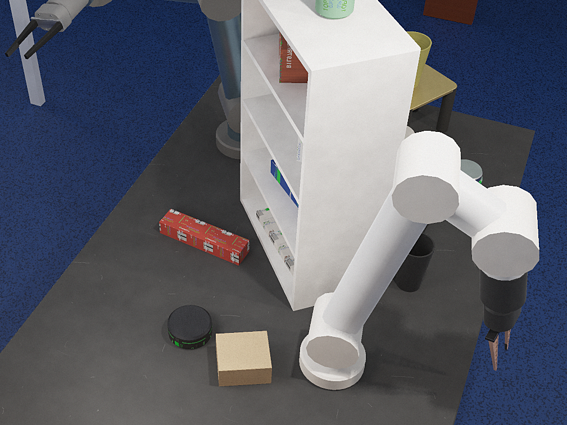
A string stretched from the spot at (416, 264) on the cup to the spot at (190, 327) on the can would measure 0.45 m.
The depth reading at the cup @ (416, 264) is 1.57 m.
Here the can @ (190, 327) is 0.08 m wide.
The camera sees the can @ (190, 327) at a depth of 1.47 m.
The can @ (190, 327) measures 0.08 m across.
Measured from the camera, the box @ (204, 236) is 1.63 m away.
